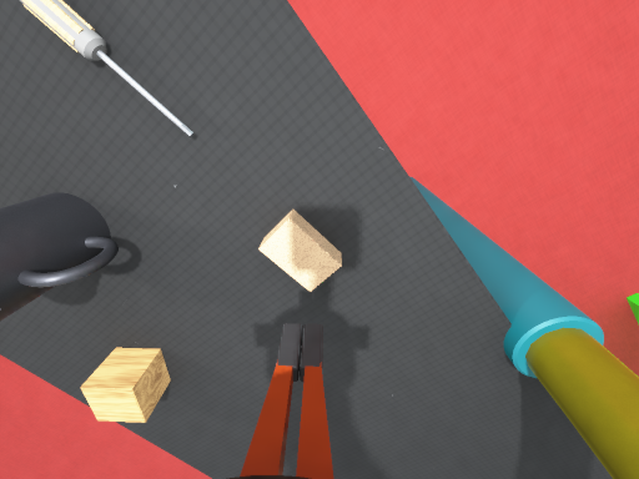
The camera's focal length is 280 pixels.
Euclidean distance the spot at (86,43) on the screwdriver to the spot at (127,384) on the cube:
30.8cm
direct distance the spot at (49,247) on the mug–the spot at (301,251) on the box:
19.5cm
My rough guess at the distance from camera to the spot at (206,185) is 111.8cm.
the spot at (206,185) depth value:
24.9cm
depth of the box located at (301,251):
24.4cm
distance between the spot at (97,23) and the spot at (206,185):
13.2cm
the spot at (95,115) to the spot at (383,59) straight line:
73.4cm
